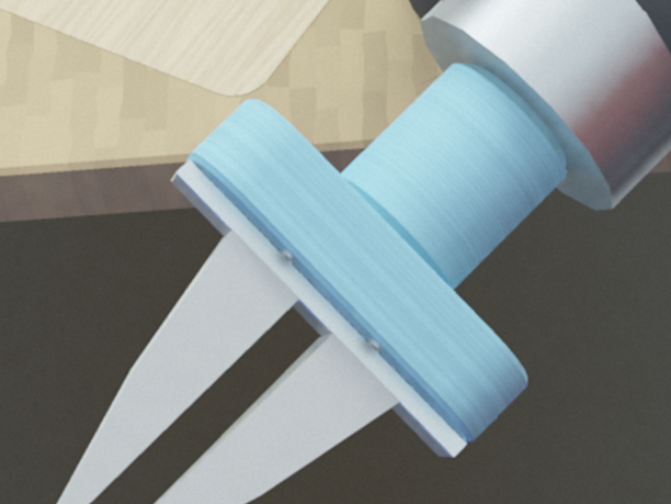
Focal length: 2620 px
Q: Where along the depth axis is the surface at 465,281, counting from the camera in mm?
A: approx. 1717 millimetres
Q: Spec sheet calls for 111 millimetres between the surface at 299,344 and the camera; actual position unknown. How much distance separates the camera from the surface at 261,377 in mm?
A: approx. 1692 millimetres
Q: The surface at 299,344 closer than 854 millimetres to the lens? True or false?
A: false
